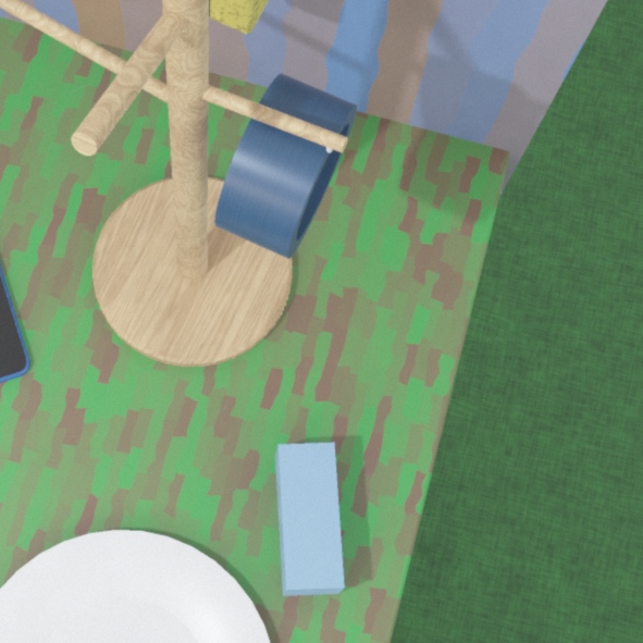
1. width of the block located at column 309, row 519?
The block located at column 309, row 519 has a width of 4.3 cm.
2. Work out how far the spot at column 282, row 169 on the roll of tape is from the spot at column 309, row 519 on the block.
A straight line from the spot at column 282, row 169 on the roll of tape to the spot at column 309, row 519 on the block would be 31.6 cm long.
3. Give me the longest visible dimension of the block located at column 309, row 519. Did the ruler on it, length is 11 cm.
Along its longest axis, the block located at column 309, row 519 measures 11 cm.
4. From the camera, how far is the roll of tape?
Relative to the camera, the roll of tape sits at a depth of 78.2 cm.
